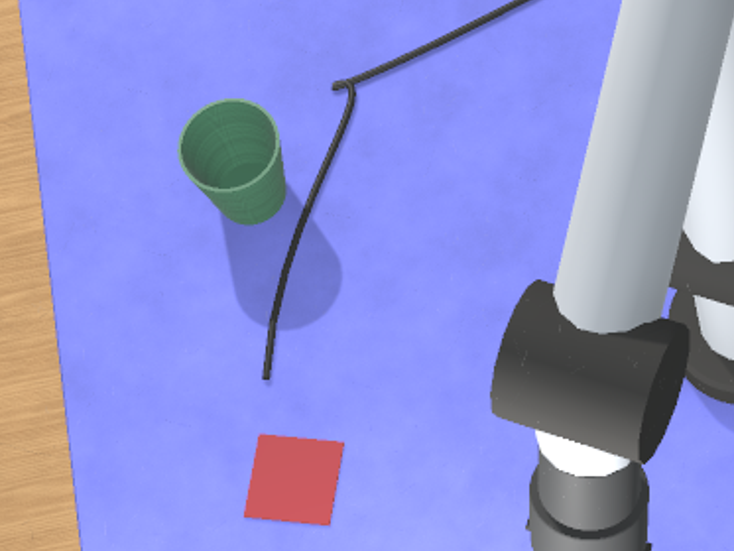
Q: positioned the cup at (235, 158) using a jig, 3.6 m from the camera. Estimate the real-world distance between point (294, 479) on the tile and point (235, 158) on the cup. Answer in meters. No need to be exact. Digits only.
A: 0.4
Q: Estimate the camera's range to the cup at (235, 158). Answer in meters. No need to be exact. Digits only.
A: 3.6
